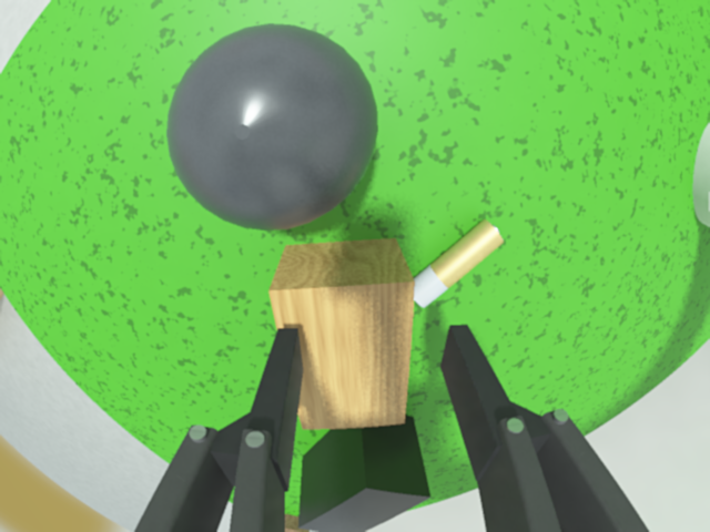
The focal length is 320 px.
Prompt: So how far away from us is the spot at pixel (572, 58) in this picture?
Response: Close to 11 cm.

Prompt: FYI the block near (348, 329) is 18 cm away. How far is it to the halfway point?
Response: That would be 9 cm.

